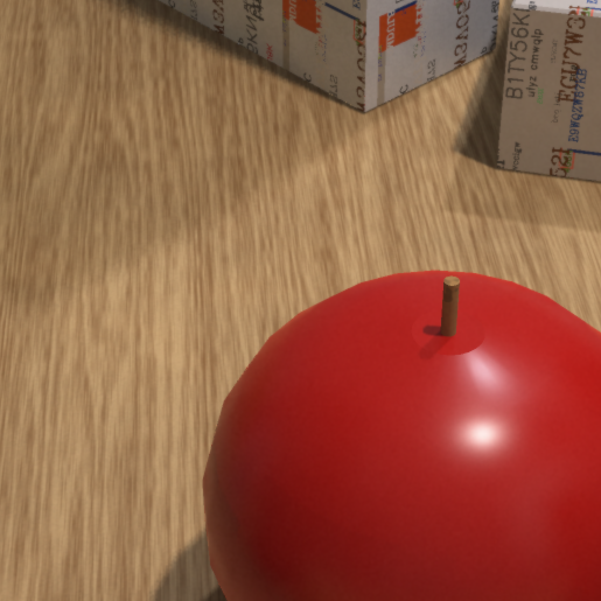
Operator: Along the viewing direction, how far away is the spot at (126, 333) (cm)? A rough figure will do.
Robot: approx. 37 centimetres
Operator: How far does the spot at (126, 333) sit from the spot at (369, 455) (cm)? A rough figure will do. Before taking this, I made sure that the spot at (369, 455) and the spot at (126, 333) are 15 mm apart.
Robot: That 15 mm doesn't fit this picture. I'd estimate 15 centimetres.
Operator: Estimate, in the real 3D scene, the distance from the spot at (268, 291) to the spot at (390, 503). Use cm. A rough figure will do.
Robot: approx. 16 centimetres
